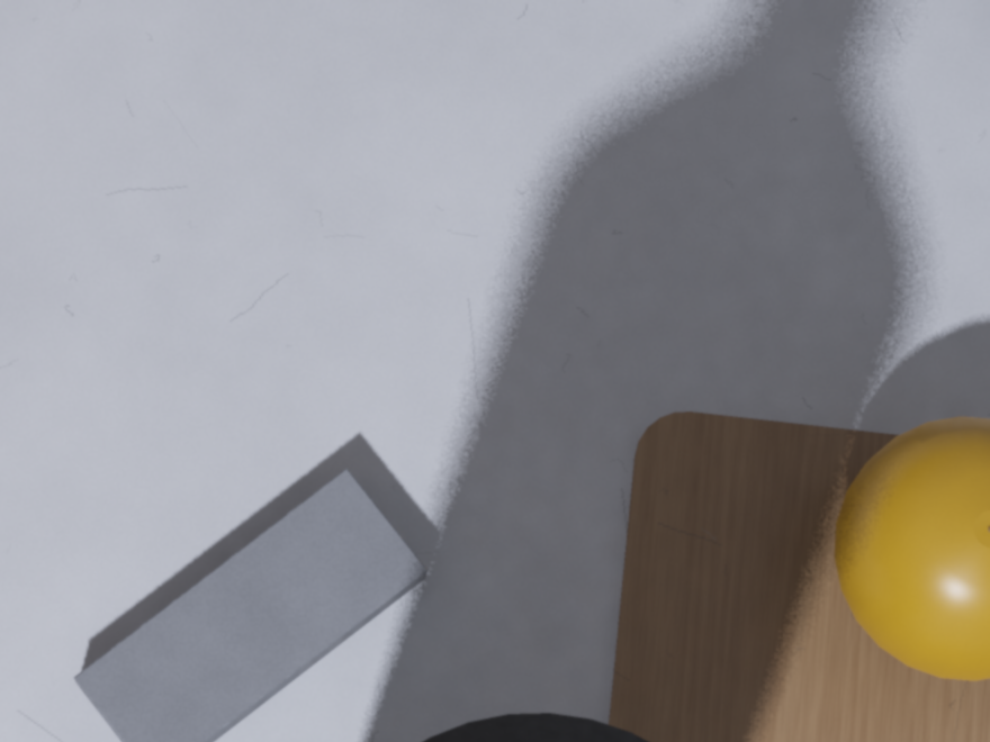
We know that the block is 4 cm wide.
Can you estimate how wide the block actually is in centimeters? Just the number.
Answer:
4
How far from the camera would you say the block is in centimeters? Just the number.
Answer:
99.5
